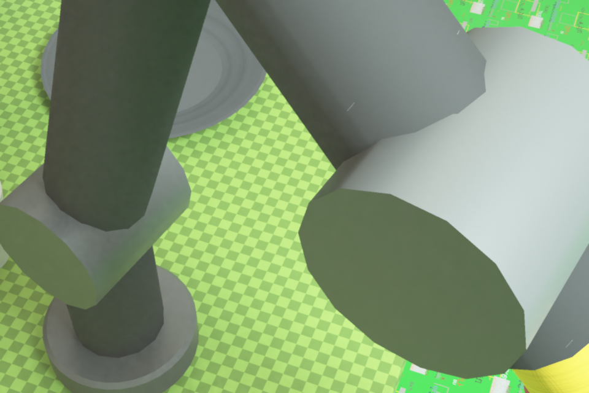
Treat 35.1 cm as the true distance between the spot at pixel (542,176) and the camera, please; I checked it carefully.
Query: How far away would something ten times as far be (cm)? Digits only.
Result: 351
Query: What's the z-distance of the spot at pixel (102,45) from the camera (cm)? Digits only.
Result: 48.9
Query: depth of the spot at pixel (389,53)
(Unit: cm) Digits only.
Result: 36.1
